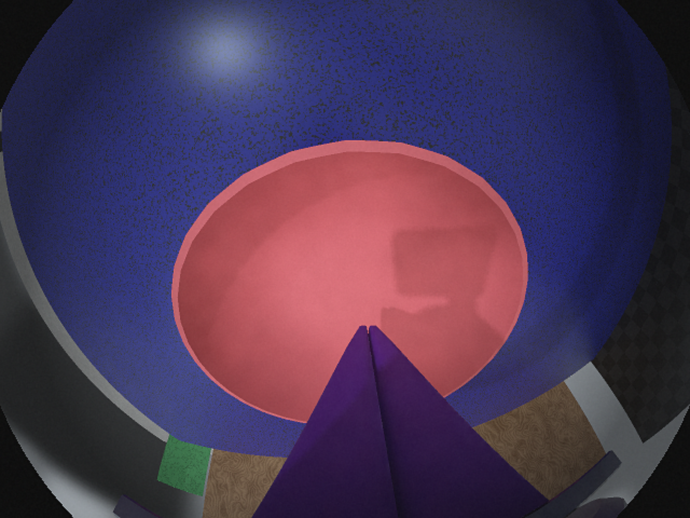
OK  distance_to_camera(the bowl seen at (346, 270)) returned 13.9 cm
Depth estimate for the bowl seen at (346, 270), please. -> The z-distance from the camera to the bowl seen at (346, 270) is 13.9 cm.
